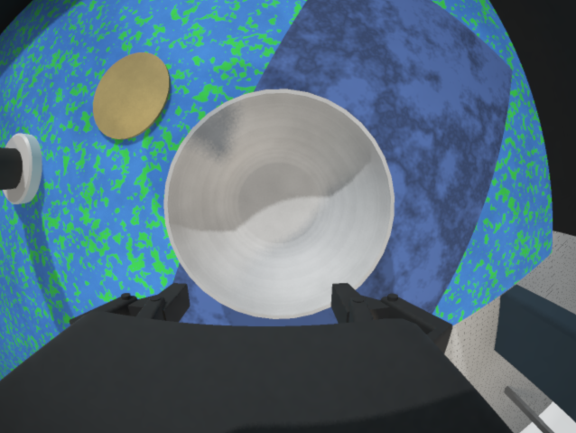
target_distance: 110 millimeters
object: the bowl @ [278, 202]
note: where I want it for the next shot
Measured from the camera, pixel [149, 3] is 178 millimeters away.
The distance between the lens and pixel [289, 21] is 193 millimeters.
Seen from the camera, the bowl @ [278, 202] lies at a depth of 212 millimeters.
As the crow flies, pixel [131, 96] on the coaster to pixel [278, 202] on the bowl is 178 millimeters.
